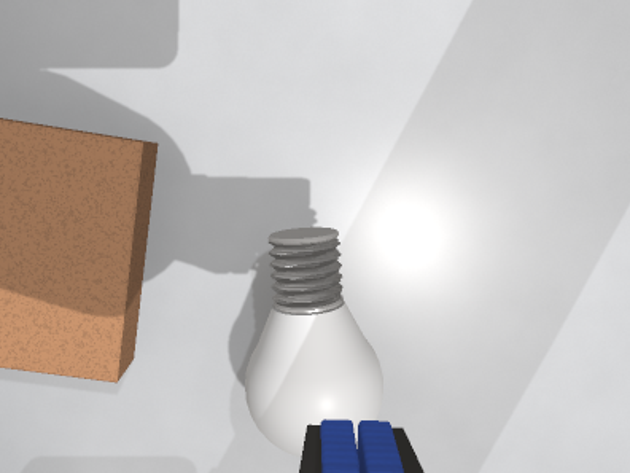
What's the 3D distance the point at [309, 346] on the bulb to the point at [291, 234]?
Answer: Just about 3.8 cm.
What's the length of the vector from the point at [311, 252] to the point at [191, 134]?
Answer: It comes to 6.9 cm.
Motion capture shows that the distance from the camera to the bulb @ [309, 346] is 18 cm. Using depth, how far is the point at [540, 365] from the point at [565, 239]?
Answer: 5.6 cm
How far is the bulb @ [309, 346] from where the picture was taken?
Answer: The camera is 18 cm from the bulb @ [309, 346].
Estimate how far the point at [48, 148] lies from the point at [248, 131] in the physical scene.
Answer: Straight line: 7.2 cm.
